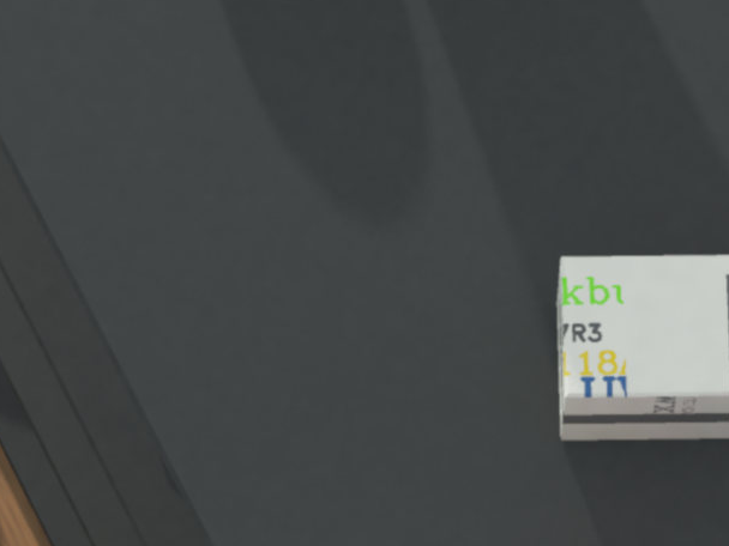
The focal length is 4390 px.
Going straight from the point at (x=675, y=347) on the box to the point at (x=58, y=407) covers 421 mm.
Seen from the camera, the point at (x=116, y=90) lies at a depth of 1223 mm.
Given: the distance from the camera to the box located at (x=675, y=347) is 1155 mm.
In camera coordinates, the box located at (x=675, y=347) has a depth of 1155 mm.
